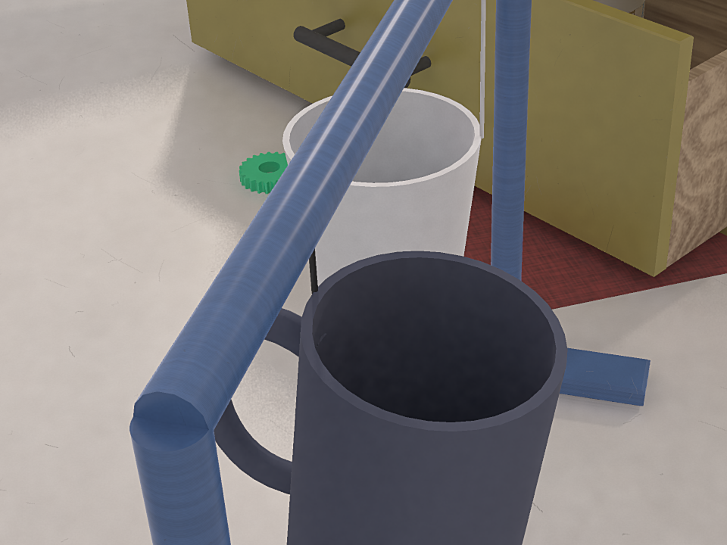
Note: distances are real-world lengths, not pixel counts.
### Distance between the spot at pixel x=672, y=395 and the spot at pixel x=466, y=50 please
About 0.256 meters.

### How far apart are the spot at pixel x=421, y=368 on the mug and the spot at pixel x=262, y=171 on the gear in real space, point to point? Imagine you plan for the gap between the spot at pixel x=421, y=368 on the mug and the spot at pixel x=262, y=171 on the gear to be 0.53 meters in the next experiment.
About 0.538 meters.

